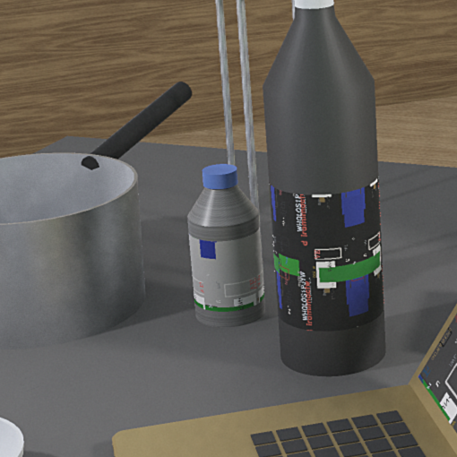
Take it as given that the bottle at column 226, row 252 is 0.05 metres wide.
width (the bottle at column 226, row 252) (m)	0.05
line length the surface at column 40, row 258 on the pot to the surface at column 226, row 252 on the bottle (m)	0.13
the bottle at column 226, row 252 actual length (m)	0.12
